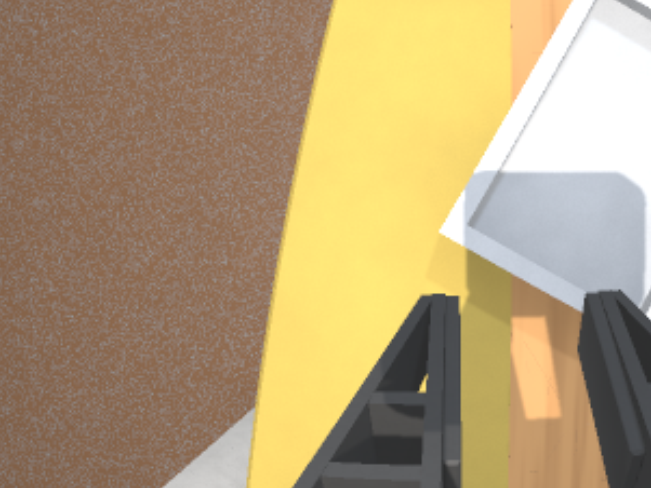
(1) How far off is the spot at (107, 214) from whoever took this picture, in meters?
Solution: 0.926 m
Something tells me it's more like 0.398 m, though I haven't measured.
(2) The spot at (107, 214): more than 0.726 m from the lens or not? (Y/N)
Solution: Y
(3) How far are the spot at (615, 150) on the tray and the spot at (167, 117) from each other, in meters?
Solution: 0.796 m
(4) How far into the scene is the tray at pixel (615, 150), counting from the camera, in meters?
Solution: 0.199 m
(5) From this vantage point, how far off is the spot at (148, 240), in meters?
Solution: 0.911 m
